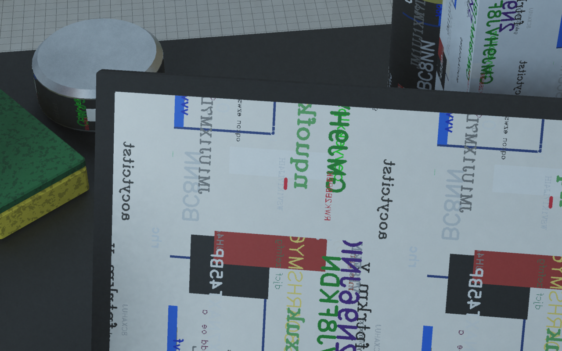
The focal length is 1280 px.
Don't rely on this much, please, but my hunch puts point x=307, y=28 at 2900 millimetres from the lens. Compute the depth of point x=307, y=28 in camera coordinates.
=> around 2083 millimetres
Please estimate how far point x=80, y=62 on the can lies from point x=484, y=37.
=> around 305 millimetres
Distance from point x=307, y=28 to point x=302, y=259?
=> around 1515 millimetres
